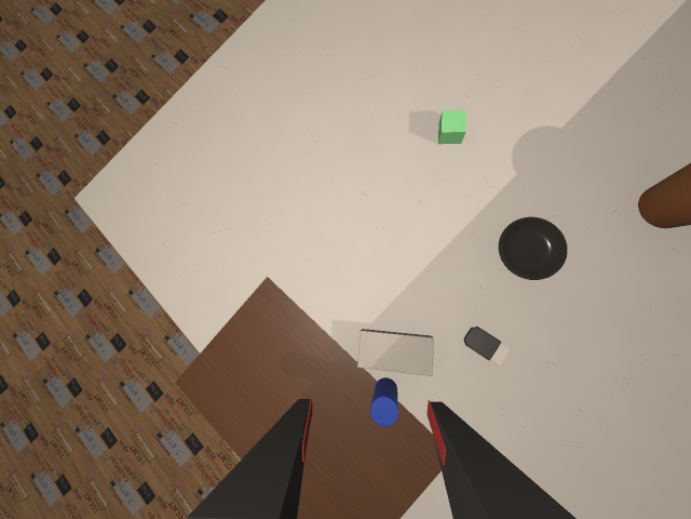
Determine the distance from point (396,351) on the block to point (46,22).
about 2116mm
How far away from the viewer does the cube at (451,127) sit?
about 410mm
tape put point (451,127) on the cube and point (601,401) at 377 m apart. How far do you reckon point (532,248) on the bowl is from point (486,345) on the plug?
about 137mm
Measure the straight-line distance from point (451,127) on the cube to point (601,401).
That 377 m doesn't fit this picture. I'd estimate 377mm.
